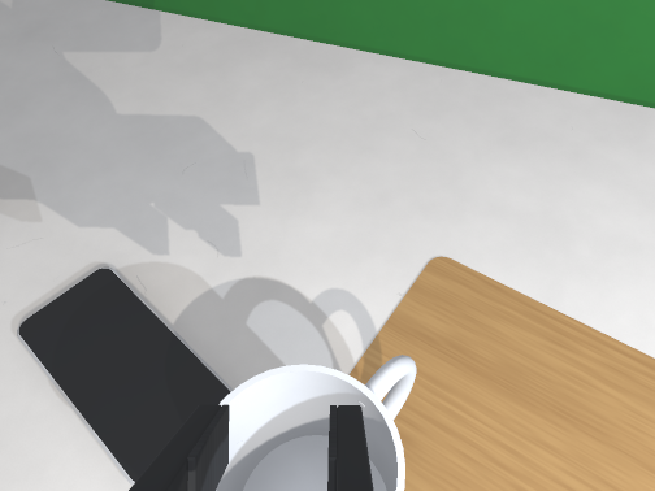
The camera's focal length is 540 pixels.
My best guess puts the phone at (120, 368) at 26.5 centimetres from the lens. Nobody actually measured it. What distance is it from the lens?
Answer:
Around 33.5 centimetres.
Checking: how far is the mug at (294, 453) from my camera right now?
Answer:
Depth: 30.1 centimetres.
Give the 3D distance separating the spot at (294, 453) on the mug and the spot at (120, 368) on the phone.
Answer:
Estimated: 11.9 centimetres.
